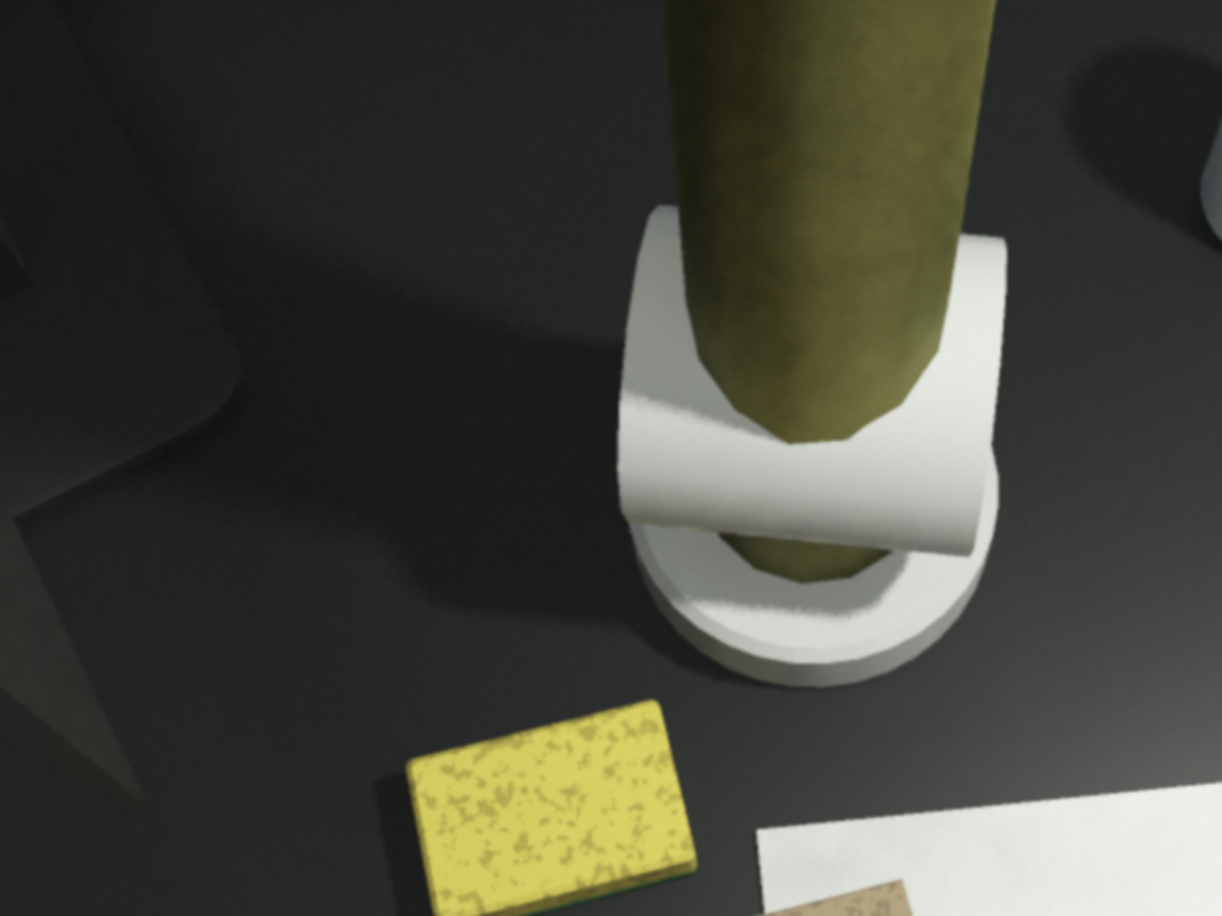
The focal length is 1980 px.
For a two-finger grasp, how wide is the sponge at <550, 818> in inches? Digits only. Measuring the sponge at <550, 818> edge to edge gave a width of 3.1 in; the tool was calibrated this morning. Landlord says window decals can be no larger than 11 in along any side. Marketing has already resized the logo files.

3.1

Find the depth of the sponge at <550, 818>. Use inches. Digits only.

34.4

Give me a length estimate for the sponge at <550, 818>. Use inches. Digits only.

4.5

